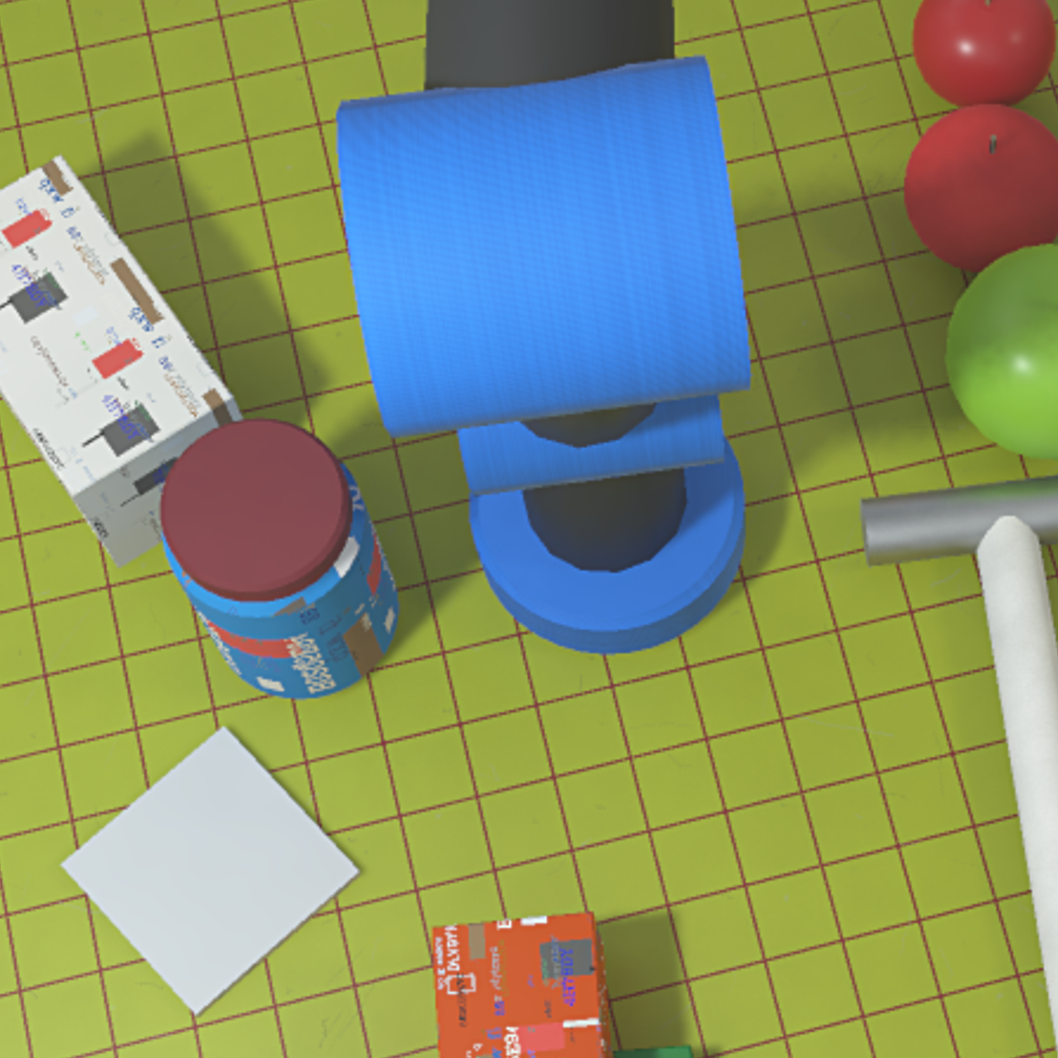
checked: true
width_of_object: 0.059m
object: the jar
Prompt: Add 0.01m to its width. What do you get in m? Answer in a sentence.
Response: It works out to 0.069m.

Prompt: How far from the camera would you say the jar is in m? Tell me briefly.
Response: 0.865m from the camera.

